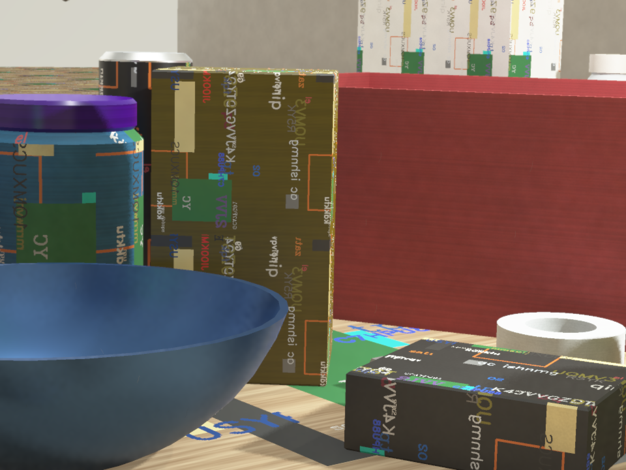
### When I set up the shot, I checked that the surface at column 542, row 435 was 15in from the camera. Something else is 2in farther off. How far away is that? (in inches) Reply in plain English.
It works out to 17in.

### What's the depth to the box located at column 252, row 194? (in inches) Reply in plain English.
It's 18.8in away.

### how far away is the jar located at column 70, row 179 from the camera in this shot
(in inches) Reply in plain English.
Depth: 21.3in.

